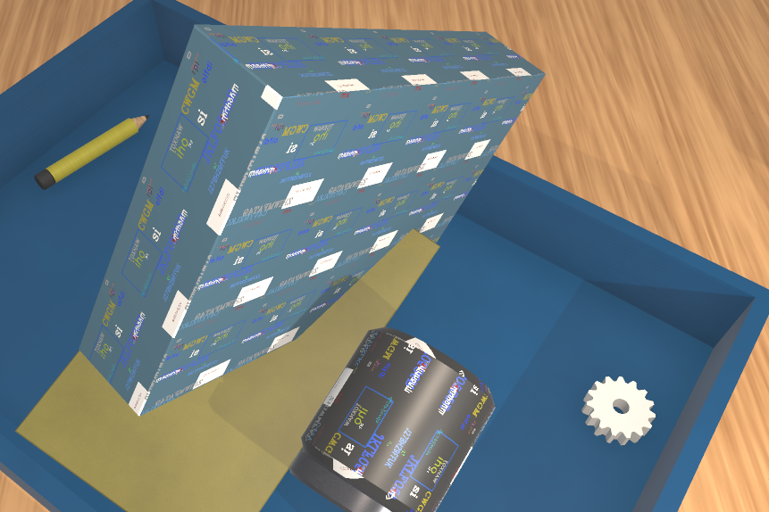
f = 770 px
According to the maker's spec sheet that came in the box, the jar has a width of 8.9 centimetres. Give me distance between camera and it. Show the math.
Actual size = 8.9 cm (from the question)
Opposite edges: (330, 392), (457, 471)
Apparent size = √((457 − 330)² + (471 − 392)²) = 150 px
Distance = focal length × actual size ÷ apparent size = 770 × 8.9 ÷ 150 = 45.7 cm
